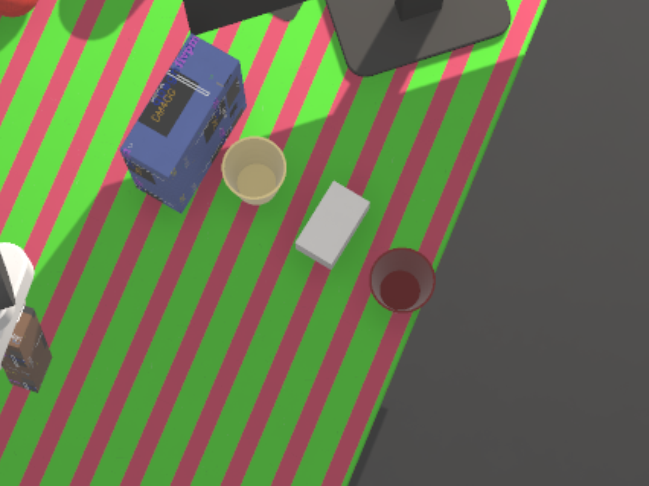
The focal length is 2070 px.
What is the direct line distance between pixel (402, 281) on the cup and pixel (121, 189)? Around 0.37 meters, point to point.
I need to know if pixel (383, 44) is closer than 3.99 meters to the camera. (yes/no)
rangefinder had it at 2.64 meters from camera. yes
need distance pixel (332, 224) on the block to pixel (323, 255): It comes to 0.04 meters.
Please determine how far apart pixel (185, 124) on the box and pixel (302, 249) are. 0.26 meters
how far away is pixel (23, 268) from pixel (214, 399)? Straight line: 0.48 meters.
